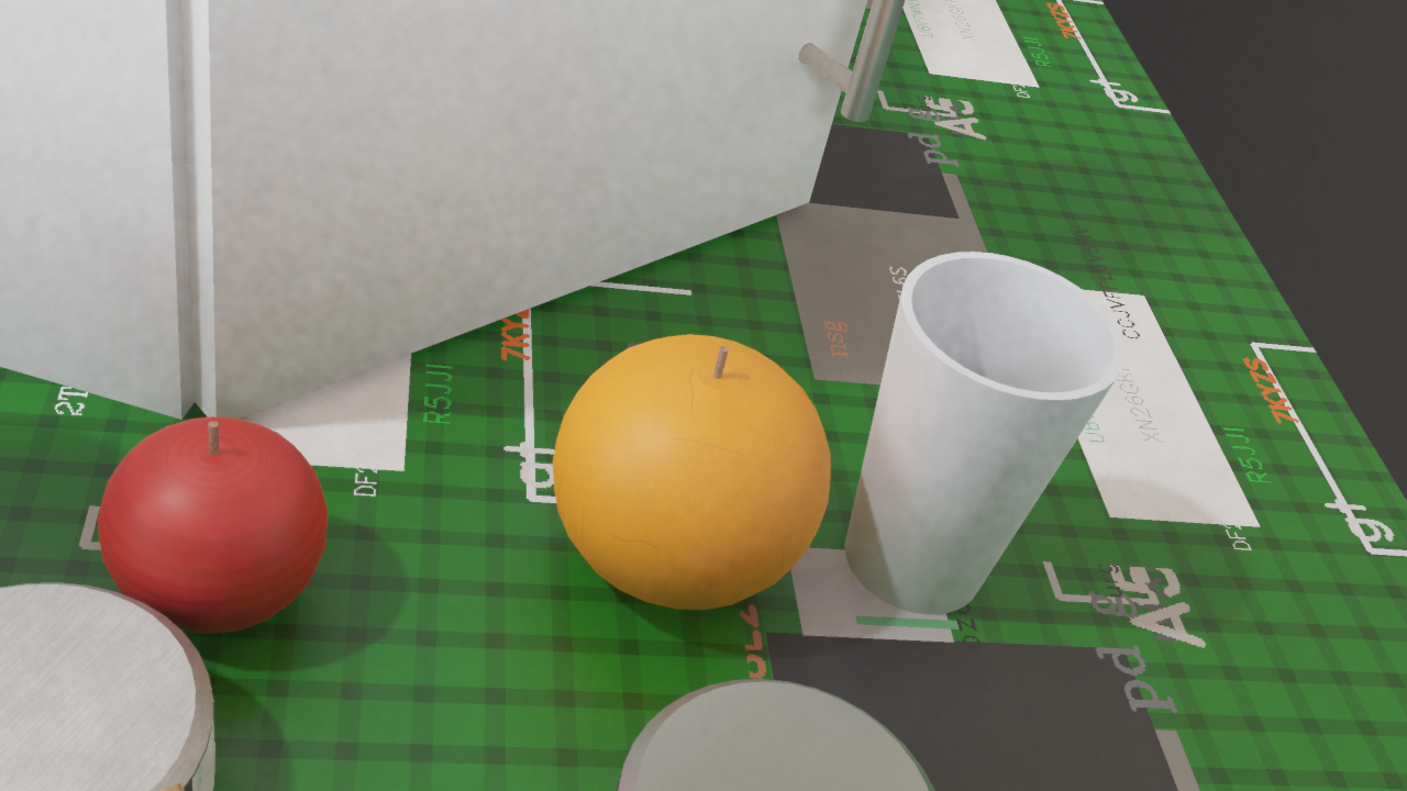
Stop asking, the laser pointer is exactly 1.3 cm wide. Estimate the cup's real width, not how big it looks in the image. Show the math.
Distance: about 44.6 cm
Endpoints: (882, 379), (1046, 486)
Size in the image = sqrt((1046 - 882)^2 + (486 - 379)^2) = 196 px
Focal length: about 1530 px
Real size = distance * size in the image / focal length = 44.6 * 196 / 1530 = 5.7 cm
